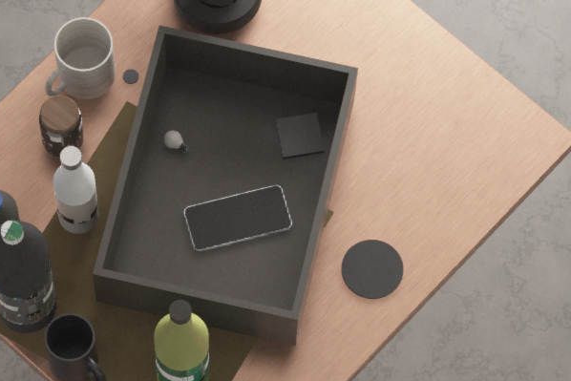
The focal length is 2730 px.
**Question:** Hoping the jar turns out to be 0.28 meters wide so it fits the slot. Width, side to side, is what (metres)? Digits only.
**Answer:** 0.06

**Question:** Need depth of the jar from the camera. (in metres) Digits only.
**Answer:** 3.99

